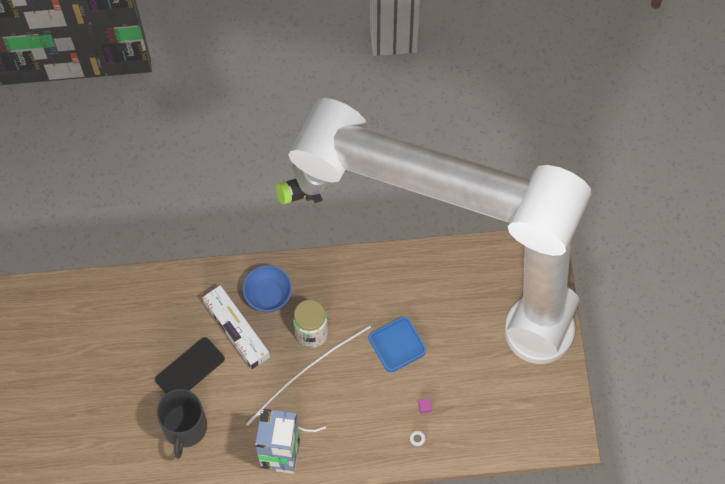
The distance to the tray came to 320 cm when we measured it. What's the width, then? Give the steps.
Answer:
Depth ≈ 320.0 cm (given)
Opposite edges: (377, 355), (417, 333)
Apparent size = √((417 - 377)² + (355 - 333)²) = 46 px
Focal length ≈ 1710 px
Physical size = depth × apparent size / focal length = 320.0 × 46 / 1710 = 8.6 cm
